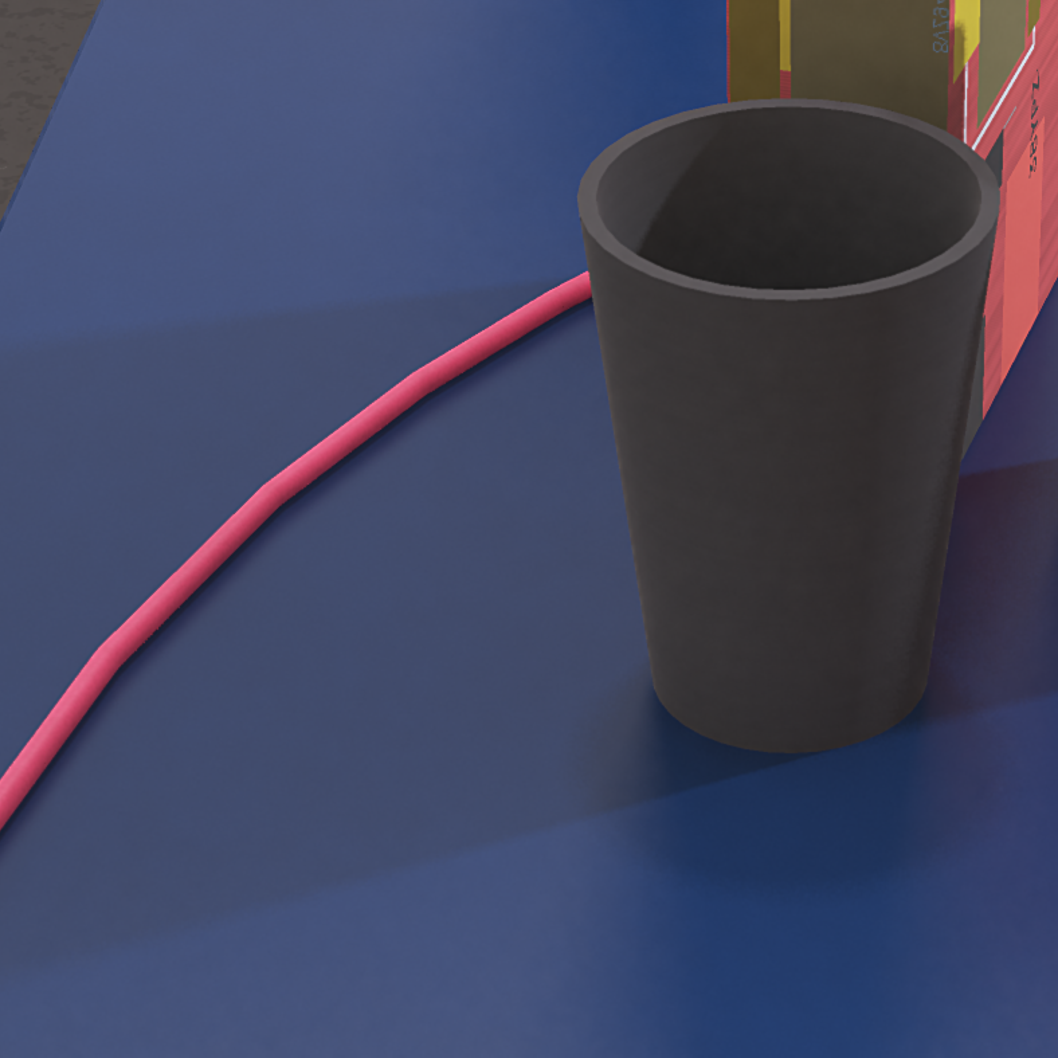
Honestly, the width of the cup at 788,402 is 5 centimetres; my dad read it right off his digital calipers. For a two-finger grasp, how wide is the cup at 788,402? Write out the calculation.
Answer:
Physical span ≈ 5.0 cm (your figure)
No estimate is needed, so the answer is 5.0 cm.
